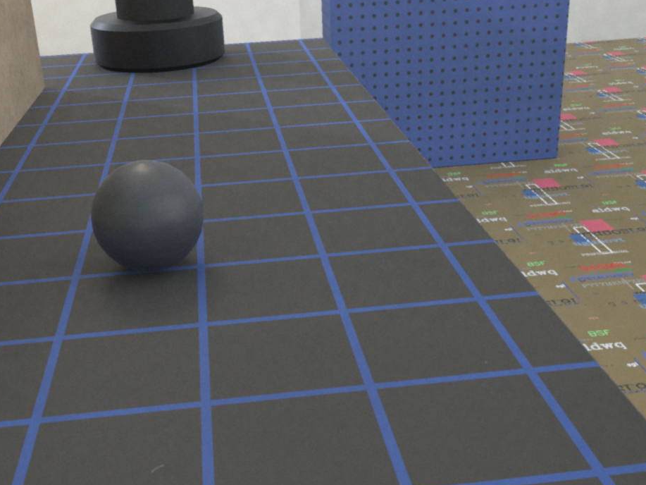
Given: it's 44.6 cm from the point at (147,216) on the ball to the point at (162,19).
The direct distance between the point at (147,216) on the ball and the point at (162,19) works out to 44.6 cm.
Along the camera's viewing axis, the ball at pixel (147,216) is 33 cm out.
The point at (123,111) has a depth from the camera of 60.9 cm.
